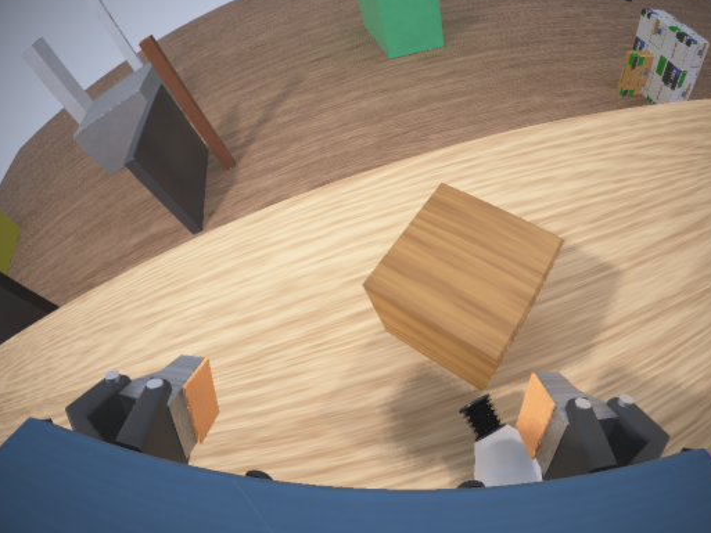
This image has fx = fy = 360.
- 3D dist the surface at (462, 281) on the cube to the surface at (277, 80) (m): 1.953
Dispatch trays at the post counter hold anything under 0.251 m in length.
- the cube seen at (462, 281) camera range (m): 0.109
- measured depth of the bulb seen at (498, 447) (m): 0.105
